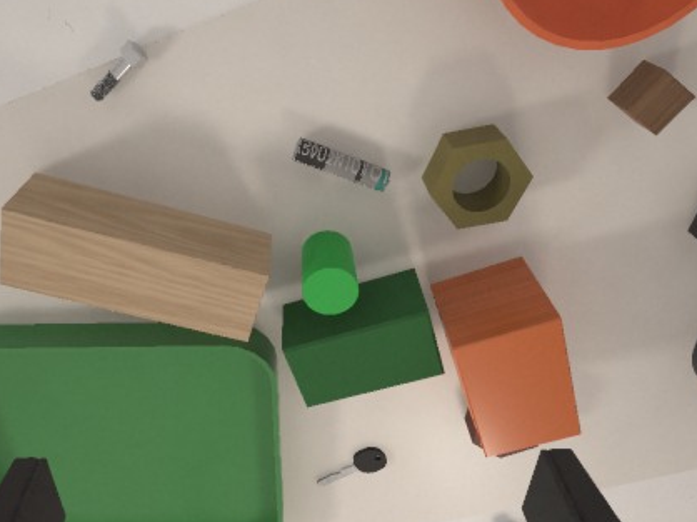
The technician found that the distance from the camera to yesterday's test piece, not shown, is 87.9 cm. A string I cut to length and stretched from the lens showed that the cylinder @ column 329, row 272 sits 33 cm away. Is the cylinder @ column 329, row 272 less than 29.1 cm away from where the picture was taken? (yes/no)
no

